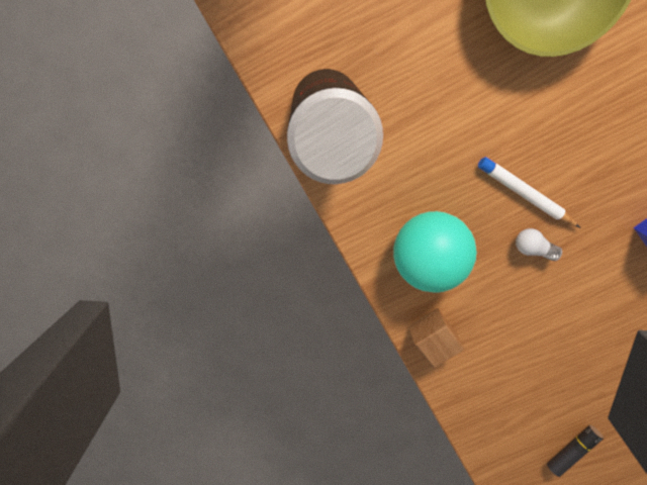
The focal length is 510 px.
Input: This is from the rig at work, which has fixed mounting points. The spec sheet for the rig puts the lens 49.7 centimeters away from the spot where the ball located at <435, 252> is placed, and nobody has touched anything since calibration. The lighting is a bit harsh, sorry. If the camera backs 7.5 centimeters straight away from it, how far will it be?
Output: 57.2 centimeters
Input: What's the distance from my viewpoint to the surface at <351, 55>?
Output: 49.8 centimeters
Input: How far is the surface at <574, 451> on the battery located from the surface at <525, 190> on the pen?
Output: 39.5 centimeters
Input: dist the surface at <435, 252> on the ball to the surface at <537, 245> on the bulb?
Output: 13.9 centimeters
